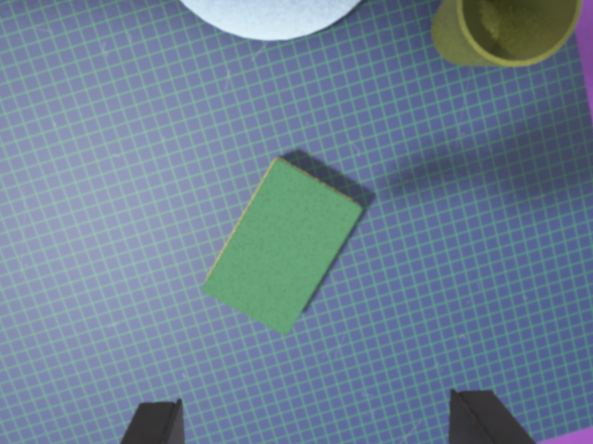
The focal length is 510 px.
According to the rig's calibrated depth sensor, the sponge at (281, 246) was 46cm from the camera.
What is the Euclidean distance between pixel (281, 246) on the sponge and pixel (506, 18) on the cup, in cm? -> 29.5cm
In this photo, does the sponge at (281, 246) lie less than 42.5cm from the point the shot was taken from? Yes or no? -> no
